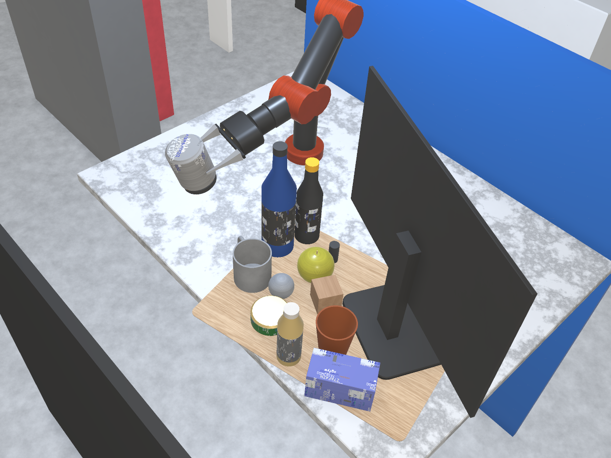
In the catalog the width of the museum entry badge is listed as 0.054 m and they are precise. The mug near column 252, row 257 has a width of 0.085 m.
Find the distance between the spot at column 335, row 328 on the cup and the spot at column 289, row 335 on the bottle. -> It comes to 0.146 m.
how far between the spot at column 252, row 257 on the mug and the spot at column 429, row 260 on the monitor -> It comes to 0.493 m.
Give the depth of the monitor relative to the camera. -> It's 1.172 m away.
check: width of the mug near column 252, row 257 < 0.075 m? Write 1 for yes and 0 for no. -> 0
